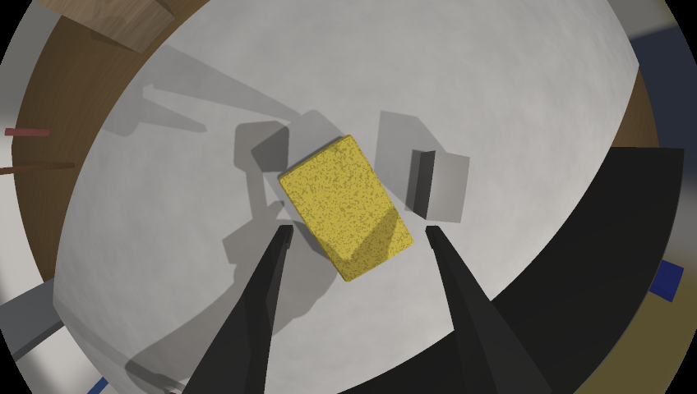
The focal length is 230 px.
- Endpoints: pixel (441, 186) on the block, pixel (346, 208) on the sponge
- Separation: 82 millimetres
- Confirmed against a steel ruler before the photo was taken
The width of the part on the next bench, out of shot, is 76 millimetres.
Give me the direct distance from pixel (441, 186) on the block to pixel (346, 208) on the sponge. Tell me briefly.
It's 82 millimetres, as stated.
